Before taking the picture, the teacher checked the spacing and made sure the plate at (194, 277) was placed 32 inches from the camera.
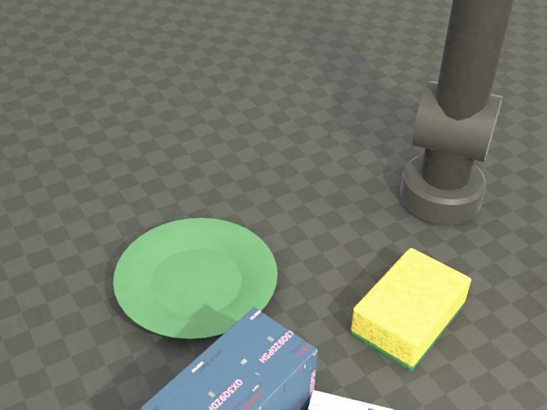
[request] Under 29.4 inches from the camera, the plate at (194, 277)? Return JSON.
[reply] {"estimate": false}
